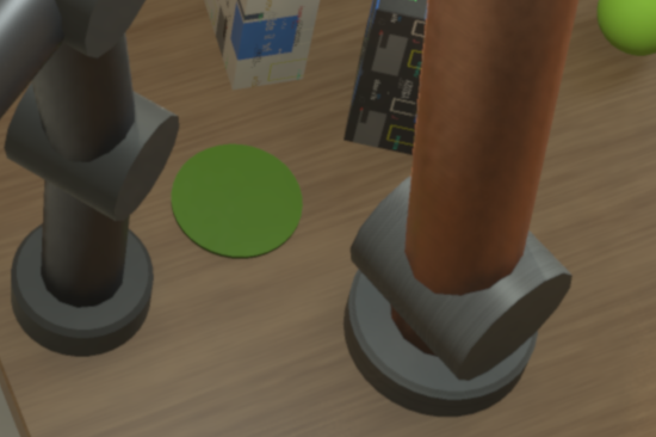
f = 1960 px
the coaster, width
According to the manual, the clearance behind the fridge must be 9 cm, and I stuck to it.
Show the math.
Distance from the camera ≈ 141.9 cm
Edge pixels: (171, 201), (302, 201)
Apparent span = 302 − 171 = 131 px
Real span = distance from the camera × apparent span ÷ focal length = 141.9 × 131 ÷ 1960 = 9.5 cm
